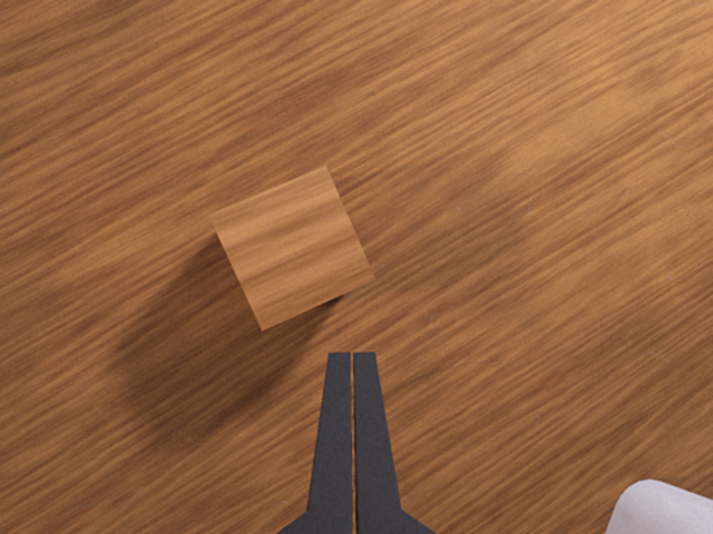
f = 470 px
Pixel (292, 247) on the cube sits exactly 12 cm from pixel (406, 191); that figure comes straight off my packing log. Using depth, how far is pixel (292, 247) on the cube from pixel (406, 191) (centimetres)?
12 centimeters.

